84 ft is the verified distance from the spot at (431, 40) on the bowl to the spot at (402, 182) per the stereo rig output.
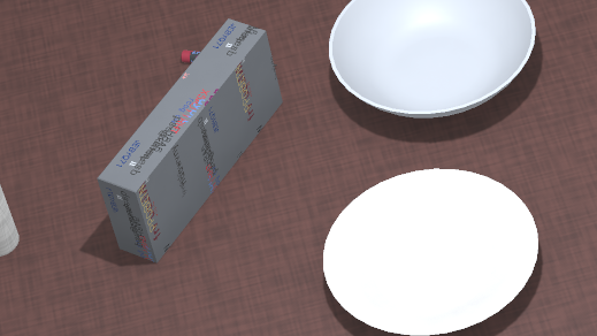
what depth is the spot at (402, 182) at Estimated at 6.7 ft.
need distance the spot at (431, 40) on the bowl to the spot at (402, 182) It looks closer to 0.6 ft, so I'd double-check that 84 ft.
